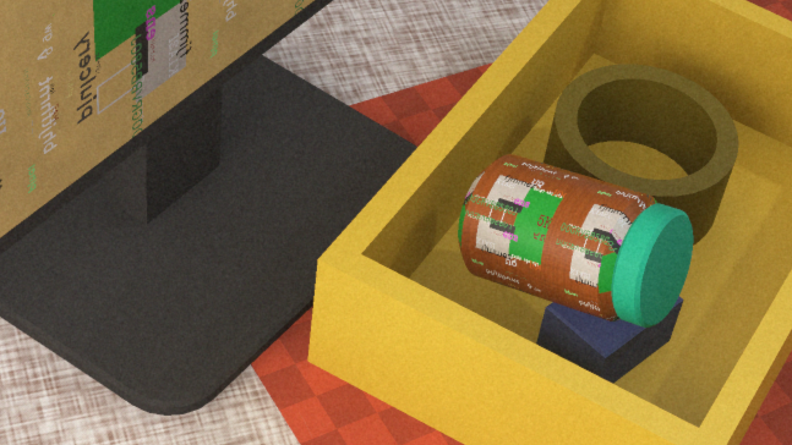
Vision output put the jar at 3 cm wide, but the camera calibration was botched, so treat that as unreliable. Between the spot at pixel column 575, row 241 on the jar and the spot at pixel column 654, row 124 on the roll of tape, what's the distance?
A string stretched from the spot at pixel column 575, row 241 on the jar to the spot at pixel column 654, row 124 on the roll of tape would measure 18 cm.
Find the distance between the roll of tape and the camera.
The roll of tape has a depth from the camera of 94 cm.
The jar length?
The span of the jar along its longest direction is 11 cm.
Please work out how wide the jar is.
In reality, the jar is 6 cm wide.
